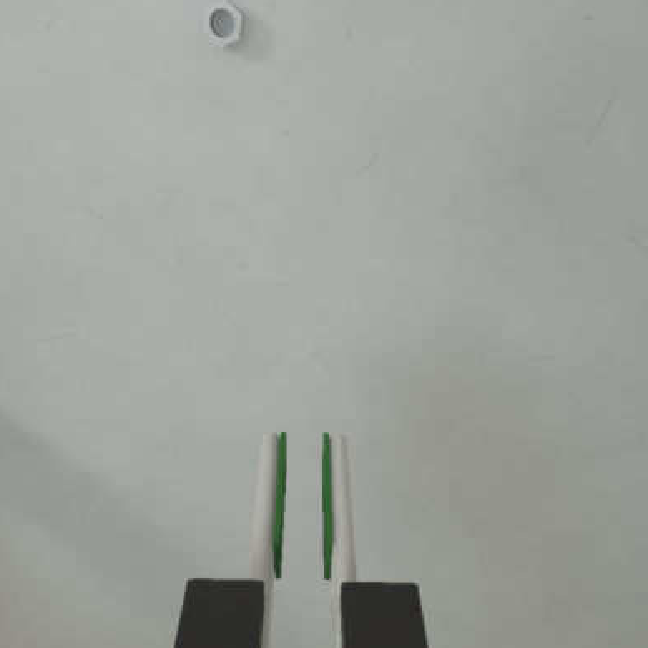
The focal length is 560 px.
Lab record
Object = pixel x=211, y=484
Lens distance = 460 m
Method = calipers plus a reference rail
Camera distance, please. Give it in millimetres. I think there's been a mix-up: it looks like 460 millimeters, not 460 m.
